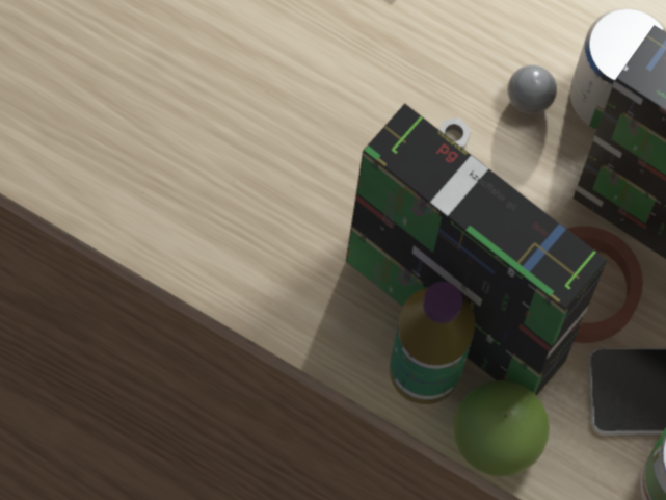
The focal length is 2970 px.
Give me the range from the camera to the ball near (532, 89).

About 2.5 m

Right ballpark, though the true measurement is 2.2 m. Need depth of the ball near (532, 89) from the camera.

2.2 m

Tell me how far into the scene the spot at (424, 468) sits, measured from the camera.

About 2.9 m

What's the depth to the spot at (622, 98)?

About 2 m

